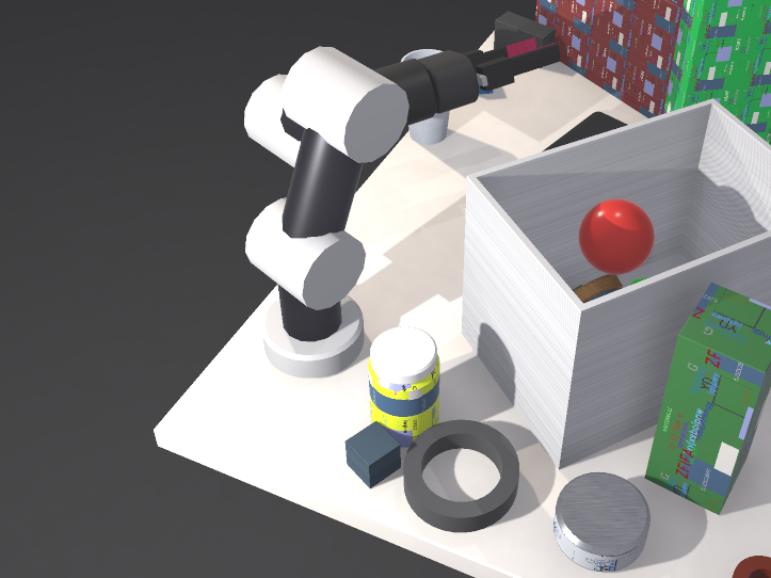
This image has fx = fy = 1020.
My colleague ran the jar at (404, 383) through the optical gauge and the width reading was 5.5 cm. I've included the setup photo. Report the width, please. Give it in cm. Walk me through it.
True size ≈ 5.5 cm (your figure)
Answer: 5.5 cm
